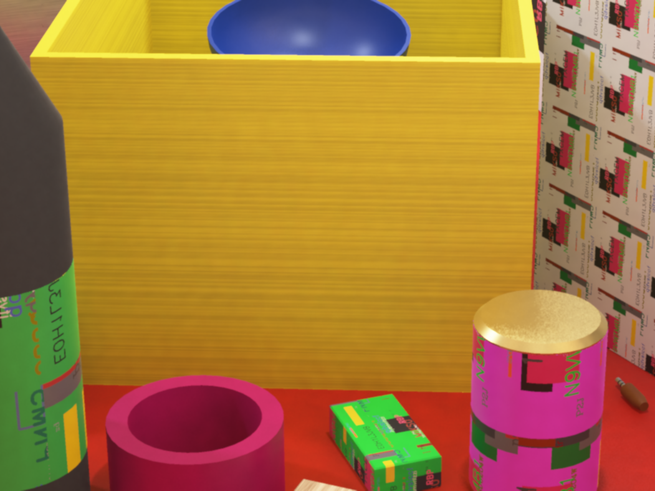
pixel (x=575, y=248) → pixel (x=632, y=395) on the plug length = 4.8 inches
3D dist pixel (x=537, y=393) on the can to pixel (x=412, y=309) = 6.4 inches
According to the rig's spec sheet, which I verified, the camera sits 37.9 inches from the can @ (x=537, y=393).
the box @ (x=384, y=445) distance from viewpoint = 40.6 inches
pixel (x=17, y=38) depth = 64.5 inches
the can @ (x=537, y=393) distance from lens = 37.9 inches
